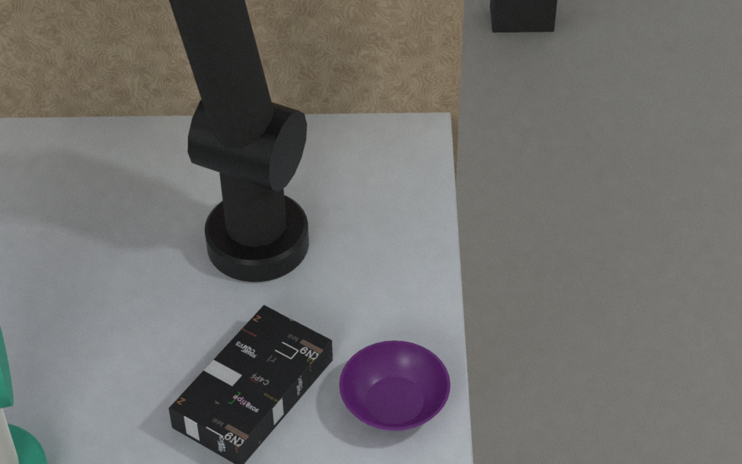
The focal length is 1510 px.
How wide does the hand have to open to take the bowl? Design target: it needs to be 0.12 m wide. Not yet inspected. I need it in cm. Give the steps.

Depth ≈ 150.2 cm
Endpoints: (339, 385), (450, 385)
Size in pixels = 450 - 339 = 111 px
Actual size = depth * size in pixels / focal length = 150.2 * 111 / 1510 = 11.0 cm
